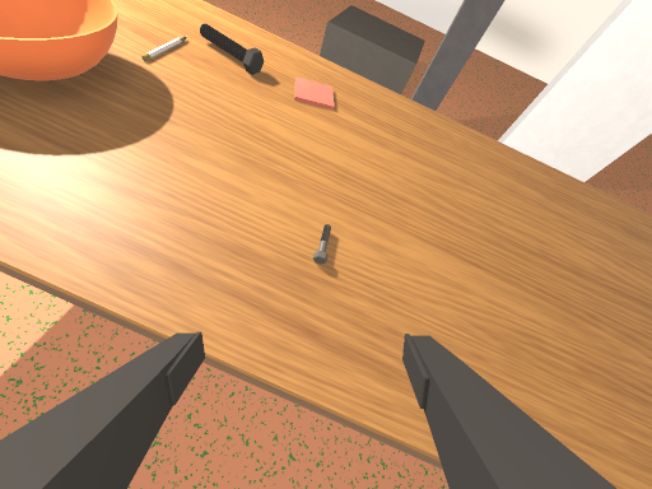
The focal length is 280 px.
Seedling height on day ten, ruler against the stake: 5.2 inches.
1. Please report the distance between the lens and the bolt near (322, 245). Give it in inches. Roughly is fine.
approximately 11 inches
